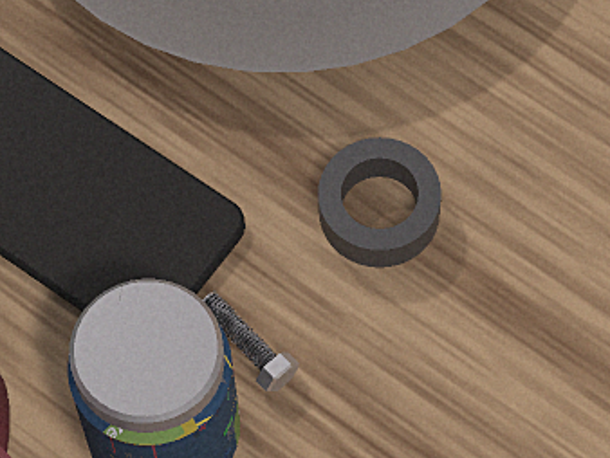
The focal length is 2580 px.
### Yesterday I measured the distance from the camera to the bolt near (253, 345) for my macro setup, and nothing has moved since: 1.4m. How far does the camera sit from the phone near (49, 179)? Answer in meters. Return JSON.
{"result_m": 1.447}

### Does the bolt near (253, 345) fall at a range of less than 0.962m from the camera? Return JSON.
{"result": false}

